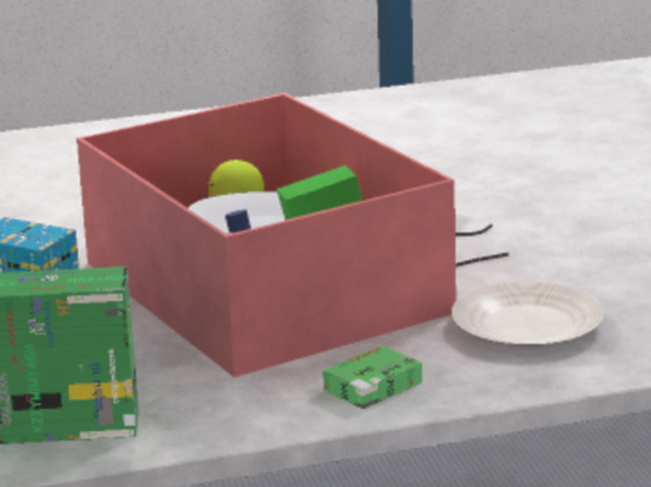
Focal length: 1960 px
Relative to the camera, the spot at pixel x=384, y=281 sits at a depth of 7.4 ft.
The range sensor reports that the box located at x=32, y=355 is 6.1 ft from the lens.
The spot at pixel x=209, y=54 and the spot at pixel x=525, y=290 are 9.7 ft apart.
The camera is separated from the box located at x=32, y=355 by 6.1 ft.
